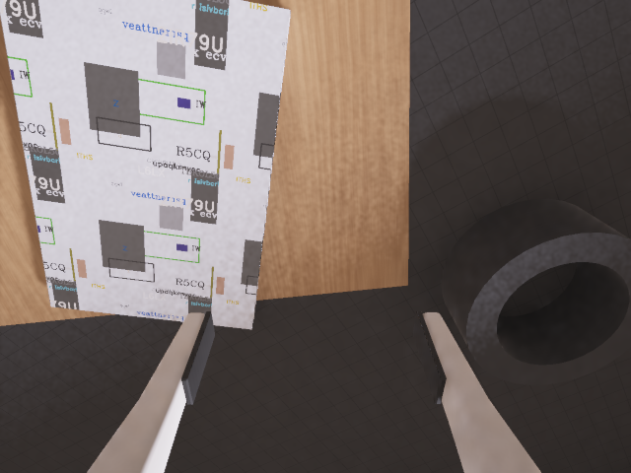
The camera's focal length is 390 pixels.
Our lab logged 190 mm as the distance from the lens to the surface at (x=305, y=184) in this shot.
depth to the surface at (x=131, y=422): 66 mm
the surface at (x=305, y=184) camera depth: 190 mm
